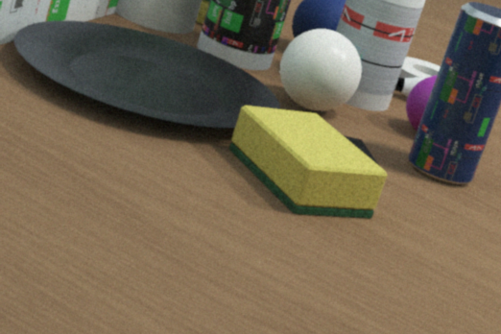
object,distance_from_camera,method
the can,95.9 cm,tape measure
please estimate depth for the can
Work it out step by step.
Depth = 95.9 cm (your figure)
So the depth is 95.9 cm.
